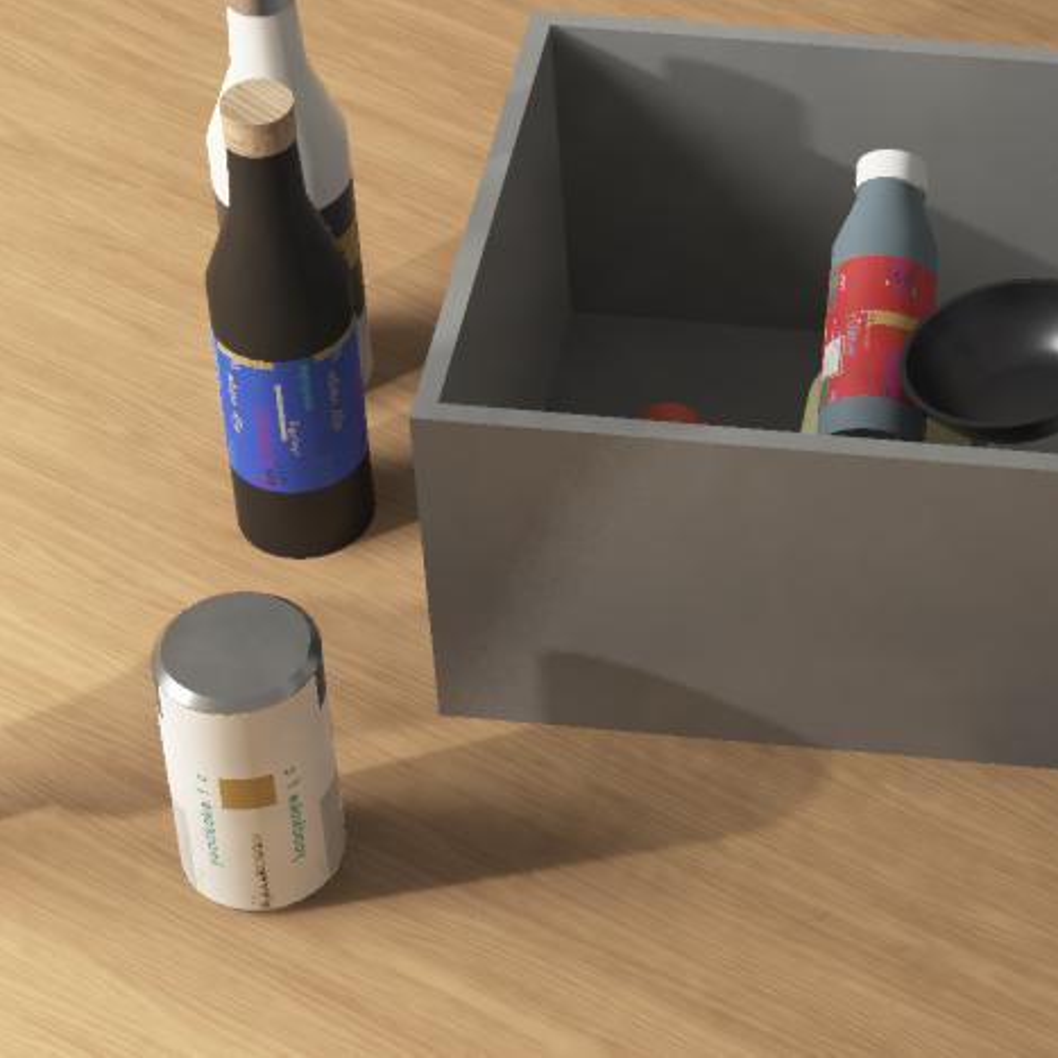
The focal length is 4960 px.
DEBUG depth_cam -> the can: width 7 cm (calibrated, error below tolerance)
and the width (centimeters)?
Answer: 7
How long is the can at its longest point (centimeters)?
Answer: 14
